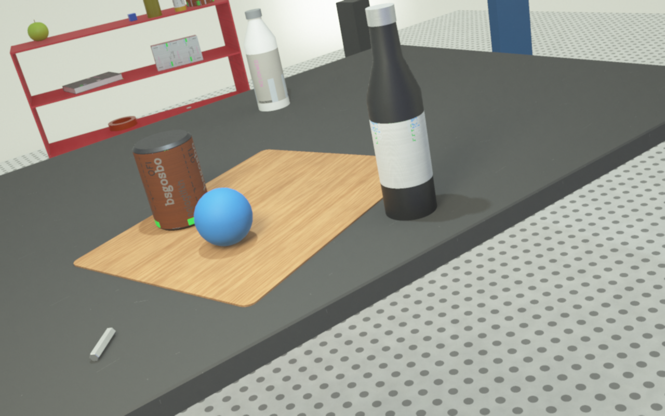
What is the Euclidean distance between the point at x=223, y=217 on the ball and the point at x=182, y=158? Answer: 121 mm
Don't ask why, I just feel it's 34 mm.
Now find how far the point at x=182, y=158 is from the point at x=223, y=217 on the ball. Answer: 121 mm
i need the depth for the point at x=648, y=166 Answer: 2850 mm
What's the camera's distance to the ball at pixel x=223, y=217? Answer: 761 mm
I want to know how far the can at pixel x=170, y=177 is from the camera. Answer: 838 mm
